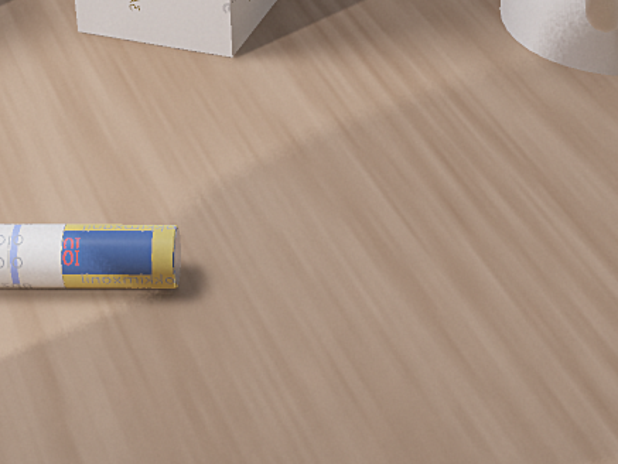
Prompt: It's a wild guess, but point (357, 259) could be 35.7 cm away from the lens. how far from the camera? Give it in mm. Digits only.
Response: 418

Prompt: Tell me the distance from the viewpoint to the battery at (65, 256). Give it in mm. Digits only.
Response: 402

